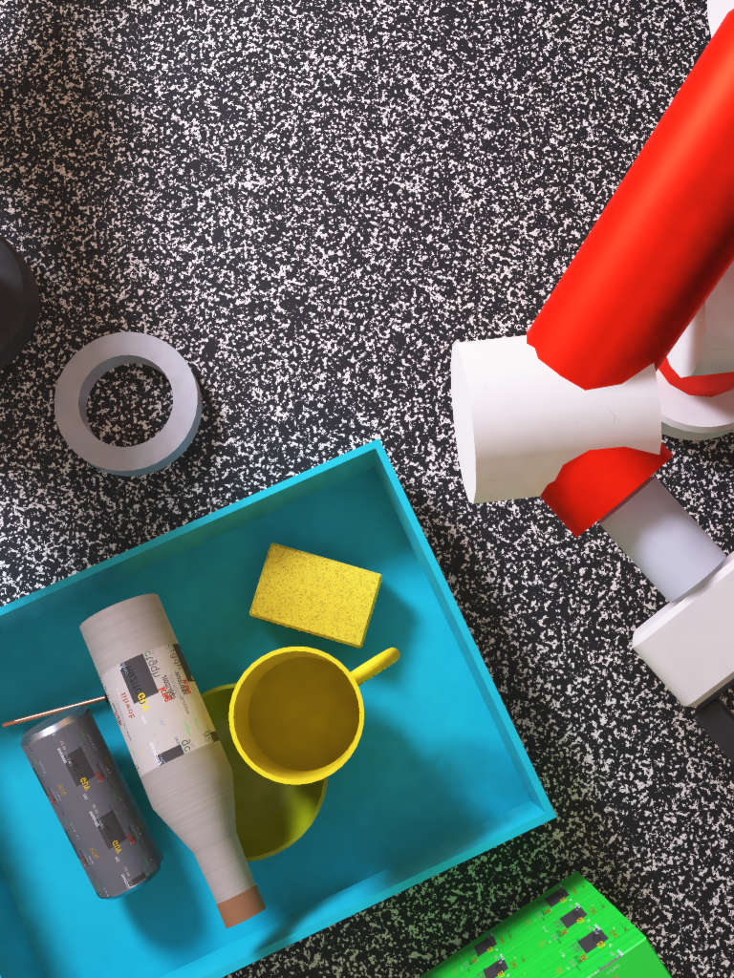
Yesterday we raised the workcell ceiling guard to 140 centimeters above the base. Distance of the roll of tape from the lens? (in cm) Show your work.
True size ≈ 11.8 cm
Opposite edges: (76, 352), (180, 456)
Size in the image = √((180 - 76)² + (456 - 352)²) = 147 px
Focal length ≈ 1060 px
Depth = focal length × true size / size in the image = 1060 × 11.8 / 147 = 85.1 cm
